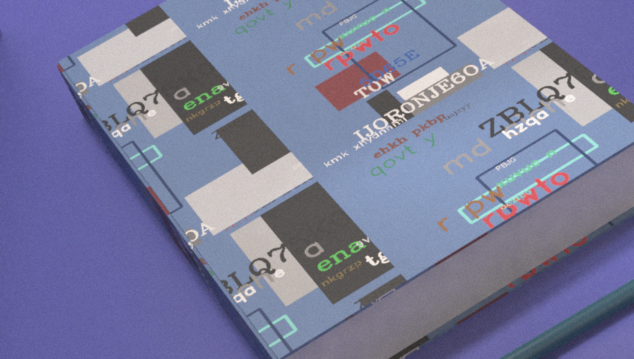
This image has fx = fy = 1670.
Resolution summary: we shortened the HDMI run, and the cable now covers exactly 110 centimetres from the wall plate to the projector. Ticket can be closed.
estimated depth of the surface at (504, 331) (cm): 43.2
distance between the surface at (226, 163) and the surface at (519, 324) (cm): 10.1
